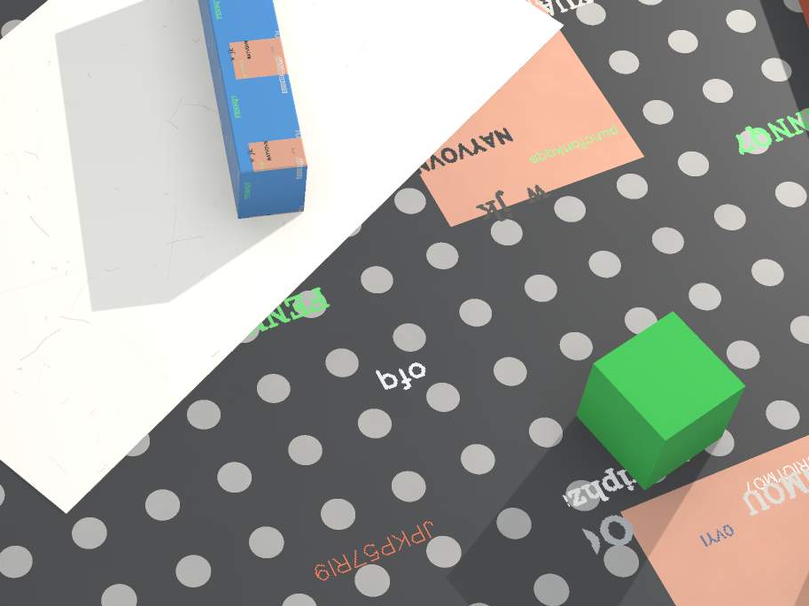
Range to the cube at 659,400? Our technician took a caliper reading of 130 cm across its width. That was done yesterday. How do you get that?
130 cm can't be right, so I'll go by the picture.
True size: about 7.6 cm
Edges: (606, 447), (711, 351)
Apparent size = sqrt((711 - 606)^2 + (447 - 351)^2) = 142 px
Focal length: about 2020 px
Depth = focal length * true size / apparent size = 2020 * 7.6 / 142 = 108.1 cm
